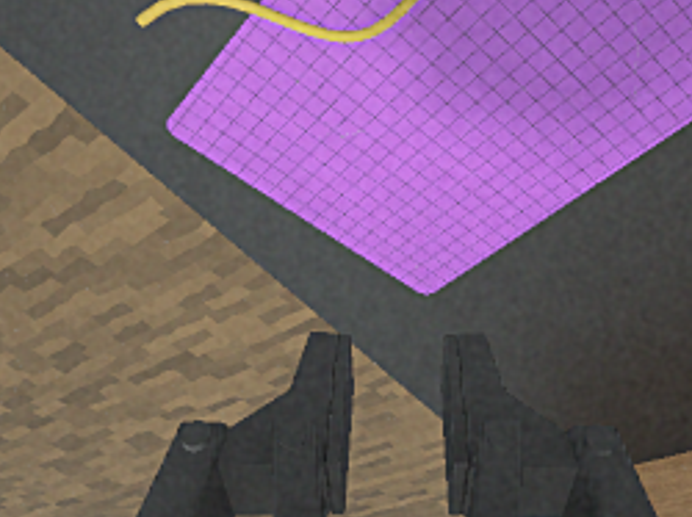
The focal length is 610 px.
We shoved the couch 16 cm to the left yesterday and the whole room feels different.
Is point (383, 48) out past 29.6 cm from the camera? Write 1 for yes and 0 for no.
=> 1
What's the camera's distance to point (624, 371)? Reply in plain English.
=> Looks like 59.1 cm.
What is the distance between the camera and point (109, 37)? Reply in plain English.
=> It's 38.2 cm away.
